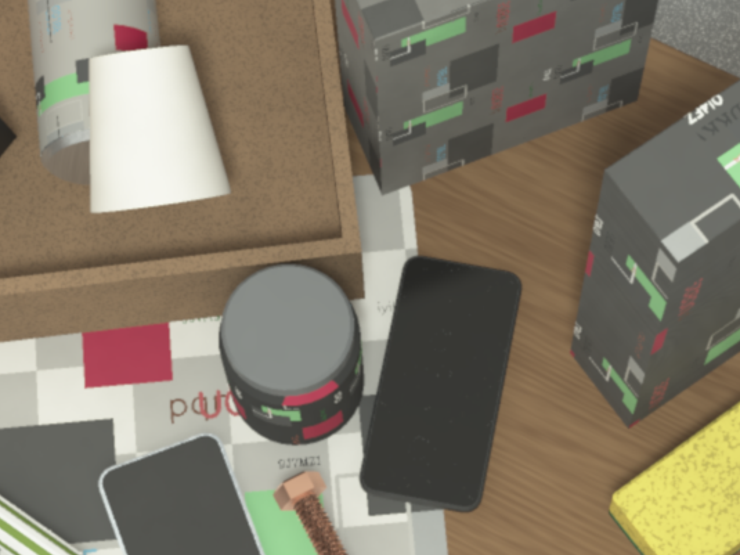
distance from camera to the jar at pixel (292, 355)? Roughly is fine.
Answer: ~119 cm
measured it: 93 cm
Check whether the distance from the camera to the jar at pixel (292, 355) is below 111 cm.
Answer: yes
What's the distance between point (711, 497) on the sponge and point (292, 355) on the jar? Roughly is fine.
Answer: ~19 cm
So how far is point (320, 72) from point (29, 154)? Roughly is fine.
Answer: ~14 cm
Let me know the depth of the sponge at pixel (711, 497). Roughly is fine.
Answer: ~96 cm
